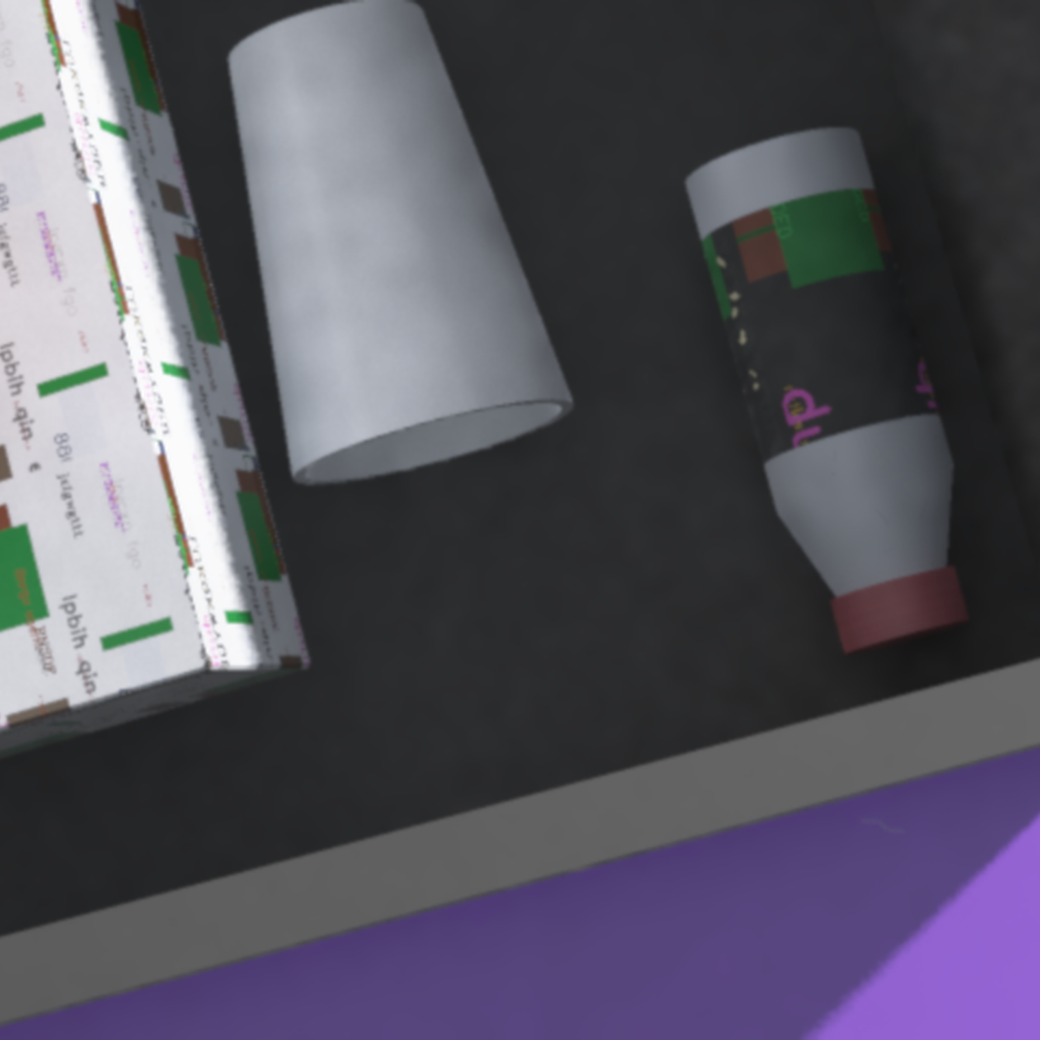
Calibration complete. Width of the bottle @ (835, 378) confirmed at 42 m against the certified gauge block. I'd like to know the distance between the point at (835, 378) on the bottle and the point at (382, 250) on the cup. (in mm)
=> That's roughly 109 millimetres.
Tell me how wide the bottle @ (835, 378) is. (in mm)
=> I think there's been a mix-up: it looks like 42 millimetres, not 42 m.
